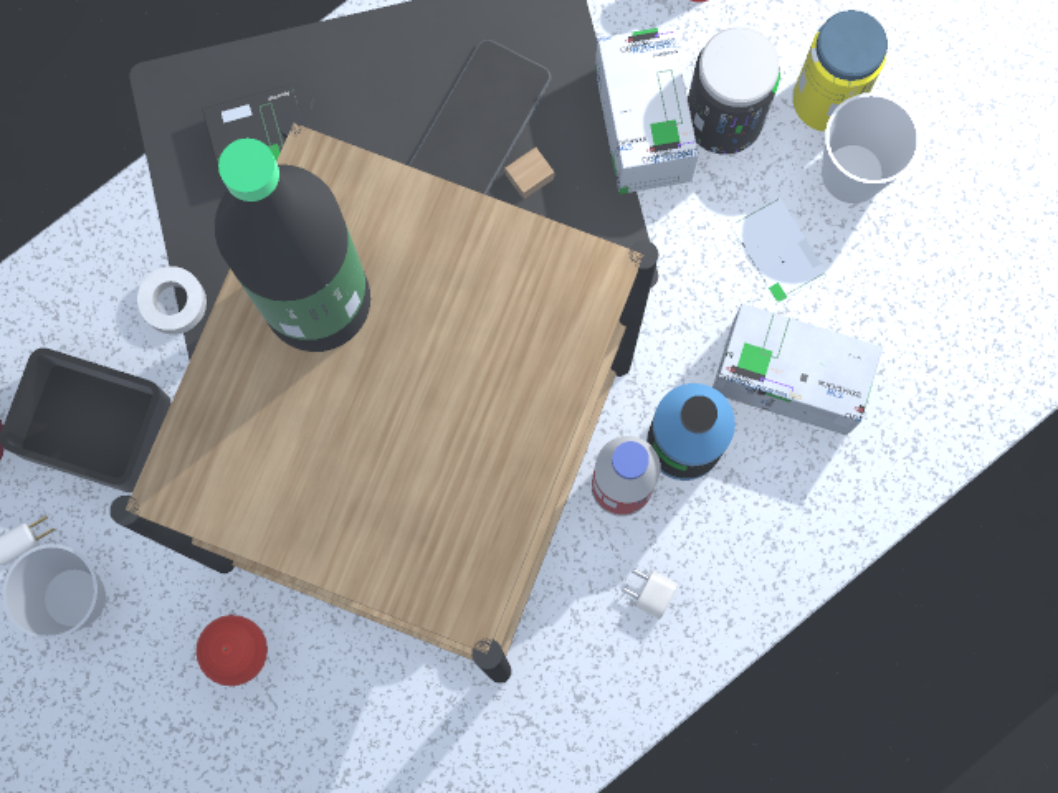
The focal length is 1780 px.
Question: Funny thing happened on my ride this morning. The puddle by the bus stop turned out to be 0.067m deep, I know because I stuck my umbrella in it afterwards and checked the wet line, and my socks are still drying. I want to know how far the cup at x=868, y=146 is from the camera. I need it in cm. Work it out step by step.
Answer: Physical span ≈ 10.0 cm
Opposite edges: (825, 185), (903, 106)
Apparent span = √((903 - 825)² + (185 - 106)²) = 111 px
Distance from the camera = focal length · physical span / apparent span = 1780 · 10.0 / 111 = 160.4 cm
